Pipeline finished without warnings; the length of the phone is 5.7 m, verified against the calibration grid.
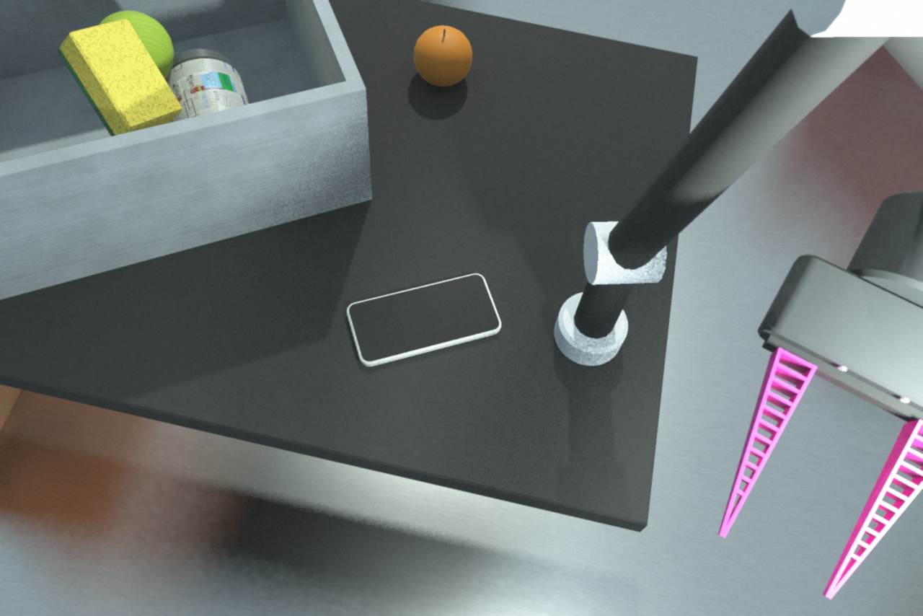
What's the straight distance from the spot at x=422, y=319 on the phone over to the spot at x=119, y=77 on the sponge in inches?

around 14.1 in

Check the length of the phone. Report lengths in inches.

That 5.7 m doesn't fit this picture. I'd estimate 5.7 in.

